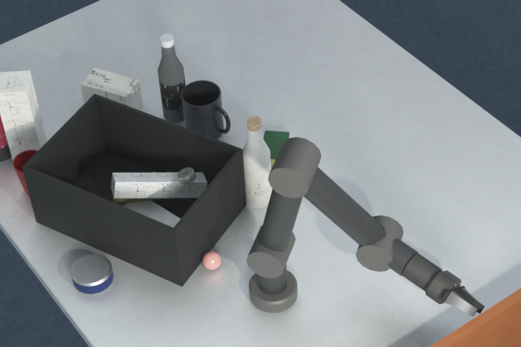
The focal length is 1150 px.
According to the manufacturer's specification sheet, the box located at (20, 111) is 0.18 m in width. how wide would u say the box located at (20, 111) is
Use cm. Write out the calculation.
Actual size ≈ 18.0 cm (your figure)
Answer: 18.0 cm
